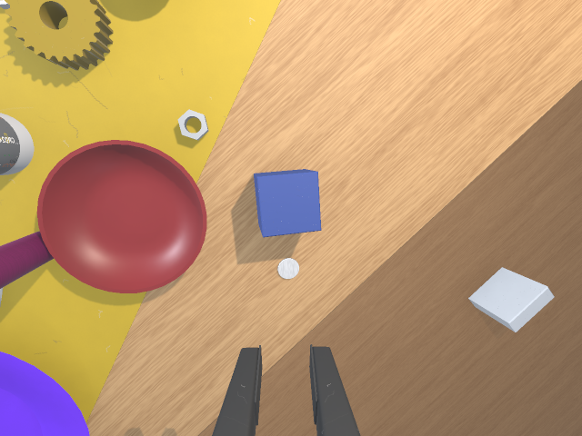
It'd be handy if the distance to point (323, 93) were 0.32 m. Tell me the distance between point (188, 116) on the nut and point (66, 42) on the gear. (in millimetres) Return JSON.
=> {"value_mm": 83}
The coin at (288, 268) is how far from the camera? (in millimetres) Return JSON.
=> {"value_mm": 275}
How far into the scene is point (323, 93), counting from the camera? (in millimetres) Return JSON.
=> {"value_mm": 252}
